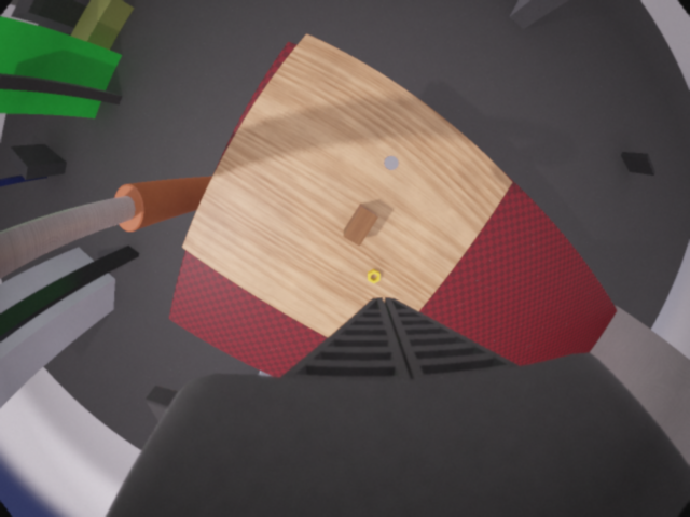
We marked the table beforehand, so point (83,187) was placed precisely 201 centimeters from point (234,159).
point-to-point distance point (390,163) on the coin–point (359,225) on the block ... 11 centimeters
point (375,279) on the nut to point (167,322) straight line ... 177 centimeters
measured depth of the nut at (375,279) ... 42 centimeters
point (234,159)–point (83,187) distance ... 201 centimeters
